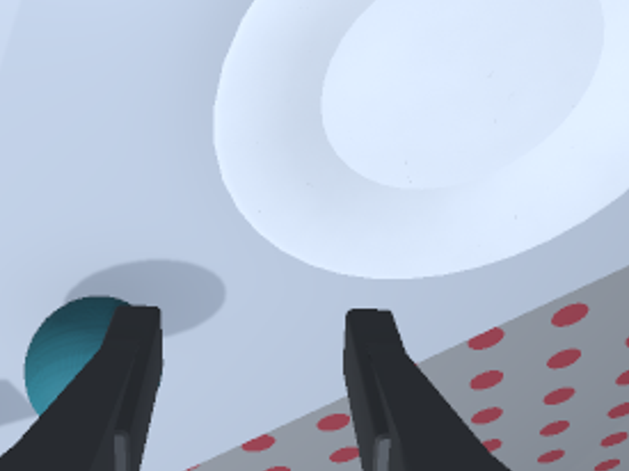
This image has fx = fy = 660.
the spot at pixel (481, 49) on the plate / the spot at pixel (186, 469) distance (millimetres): 323
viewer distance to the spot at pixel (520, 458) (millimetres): 533
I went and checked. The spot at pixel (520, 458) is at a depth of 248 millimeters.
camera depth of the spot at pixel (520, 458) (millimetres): 248
